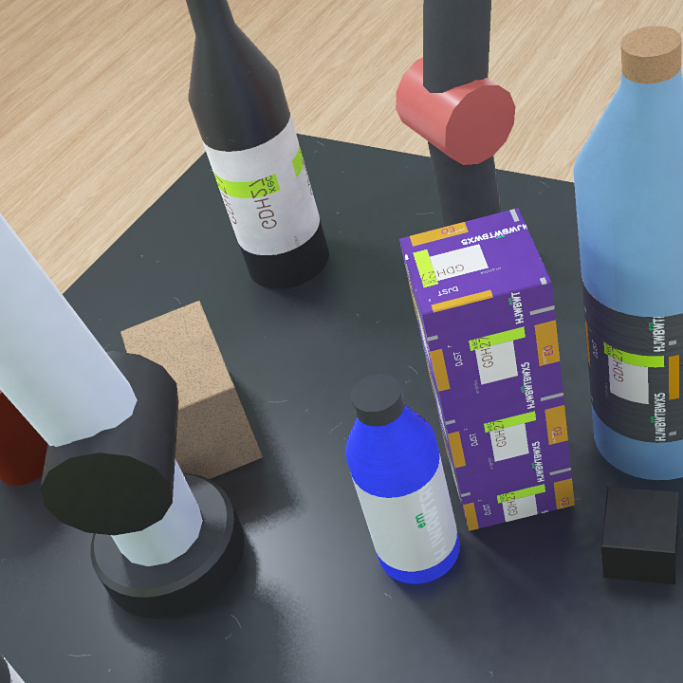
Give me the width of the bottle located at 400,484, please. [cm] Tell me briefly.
Width-wise, the bottle located at 400,484 comes in at 5.4 cm.
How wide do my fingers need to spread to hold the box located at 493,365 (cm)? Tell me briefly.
Measured across, the box located at 493,365 comes to 7.7 cm.
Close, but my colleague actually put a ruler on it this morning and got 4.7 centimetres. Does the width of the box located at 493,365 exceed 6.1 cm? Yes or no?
No.
